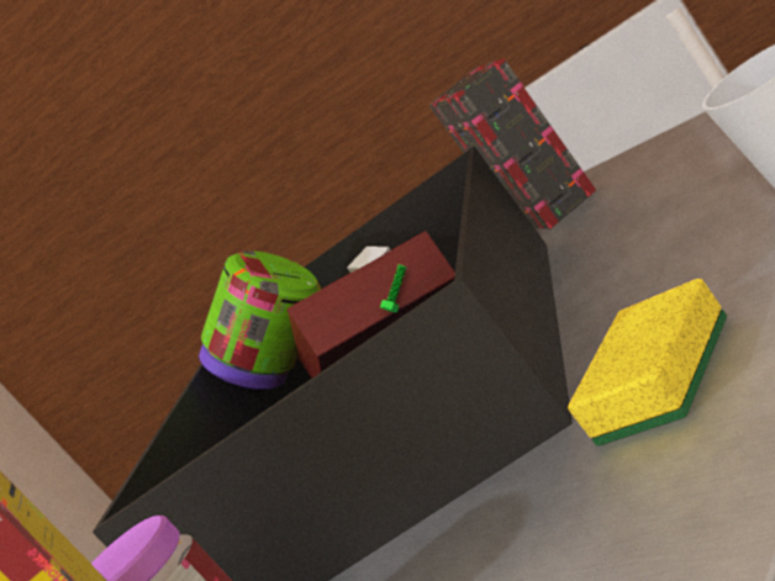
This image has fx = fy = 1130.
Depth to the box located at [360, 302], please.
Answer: Roughly 928 millimetres.
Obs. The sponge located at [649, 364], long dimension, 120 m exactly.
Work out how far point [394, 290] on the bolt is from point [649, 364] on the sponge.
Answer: Estimated: 334 millimetres.
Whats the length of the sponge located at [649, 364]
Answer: 120 m can't be right. It looks like about 116 millimetres.
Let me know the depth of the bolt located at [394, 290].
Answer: It's about 921 millimetres away.
